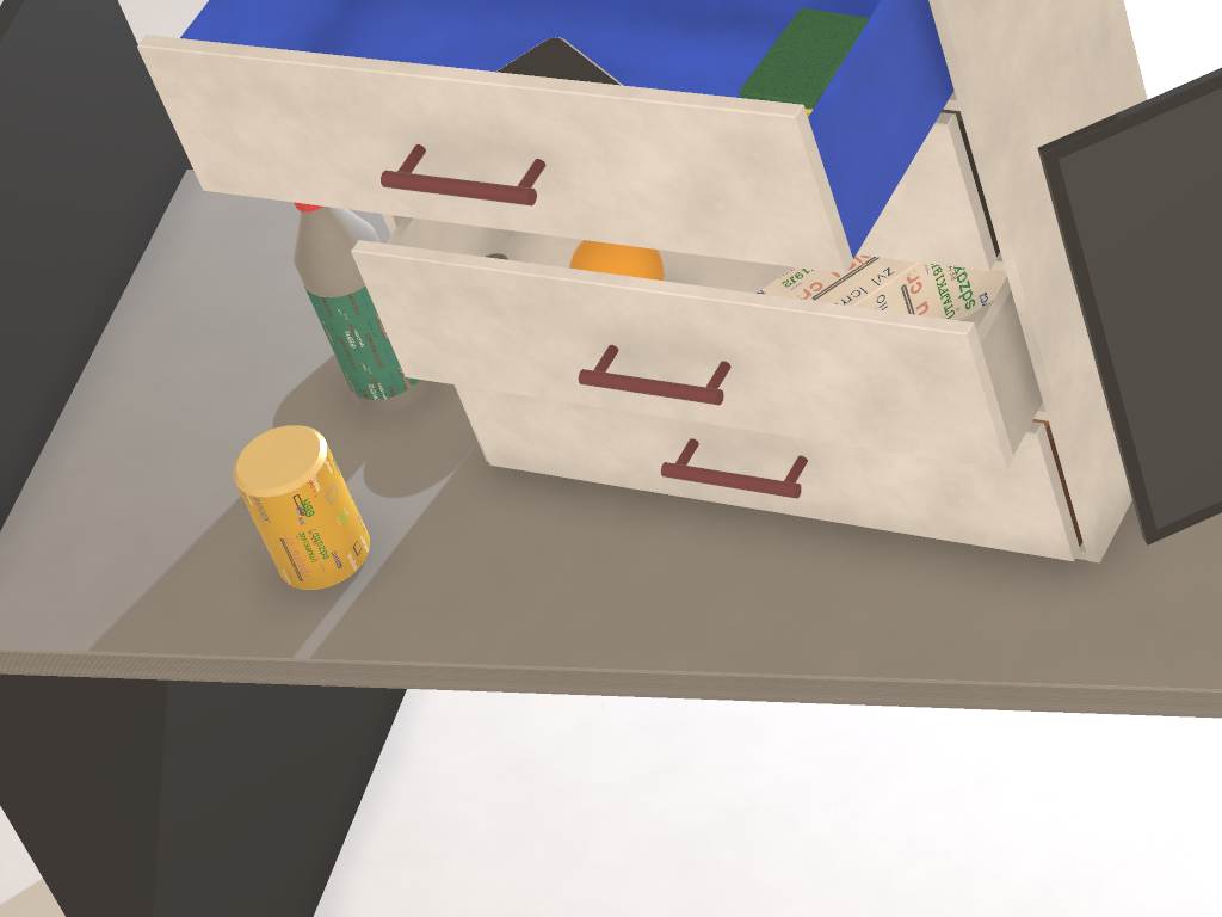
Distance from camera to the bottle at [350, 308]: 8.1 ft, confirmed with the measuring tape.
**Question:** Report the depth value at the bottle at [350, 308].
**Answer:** 8.1 ft

